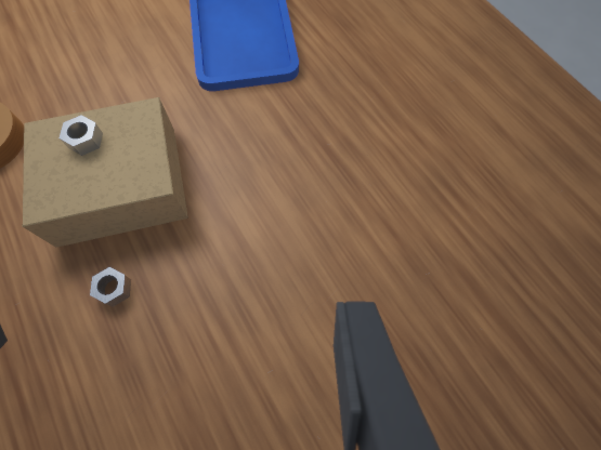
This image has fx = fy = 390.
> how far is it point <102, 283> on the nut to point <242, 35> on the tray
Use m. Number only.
0.29
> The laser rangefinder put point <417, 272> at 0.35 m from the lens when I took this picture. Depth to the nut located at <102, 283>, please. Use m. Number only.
0.34
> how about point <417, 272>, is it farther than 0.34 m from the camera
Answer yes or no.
Yes
